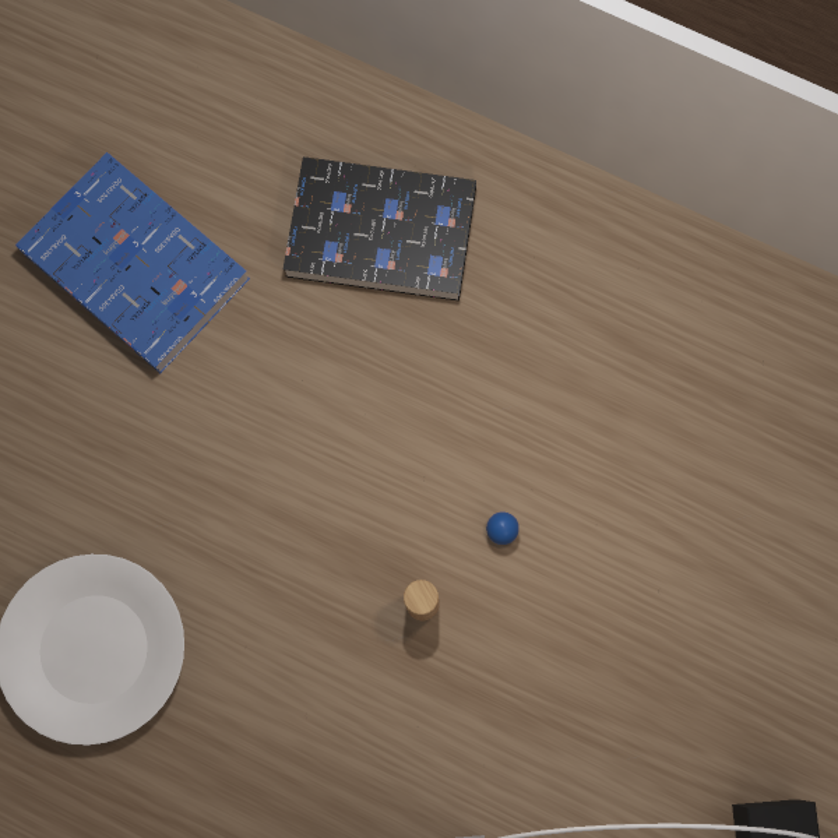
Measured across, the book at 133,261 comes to 0.16 m.
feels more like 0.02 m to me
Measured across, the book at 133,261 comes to 0.16 m.
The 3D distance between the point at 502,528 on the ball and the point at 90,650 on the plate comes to 0.51 m.
